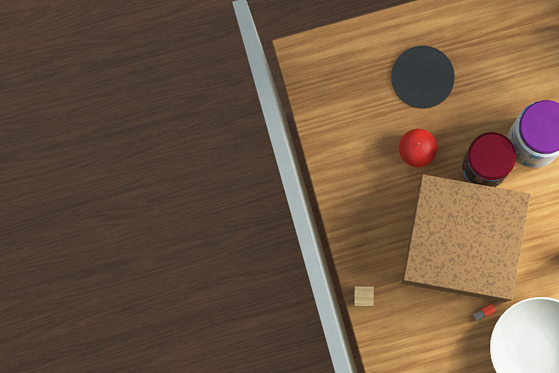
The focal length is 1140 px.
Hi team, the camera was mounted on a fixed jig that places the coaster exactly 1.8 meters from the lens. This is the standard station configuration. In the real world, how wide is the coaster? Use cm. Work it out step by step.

Distance from the camera = 180.0 cm (given)
Edge pixels: (394, 91), (450, 63)
Size in pixels = sqrt((450 - 394)**2 + (91 - 63)**2) = 63 px
Physical size = distance from the camera * size in pixels / focal length = 180.0 * 63 / 1140 = 9.9 cm
